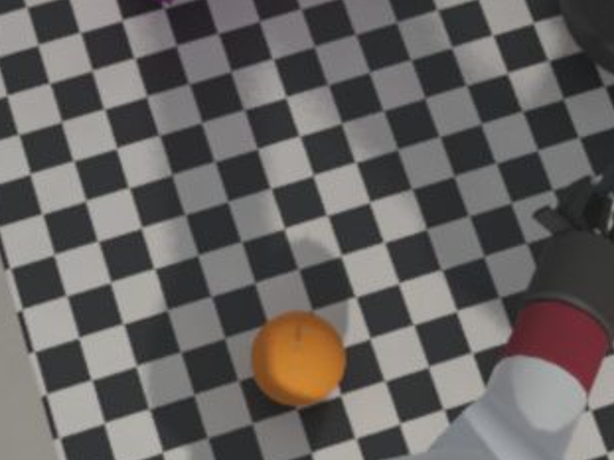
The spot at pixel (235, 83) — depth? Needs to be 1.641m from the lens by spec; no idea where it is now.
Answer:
1.205m, roughly.
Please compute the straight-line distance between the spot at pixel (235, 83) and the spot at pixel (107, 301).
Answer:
Roughly 0.175m in a straight line.
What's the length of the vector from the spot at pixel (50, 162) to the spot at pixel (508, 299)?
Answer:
Estimated: 0.32m.
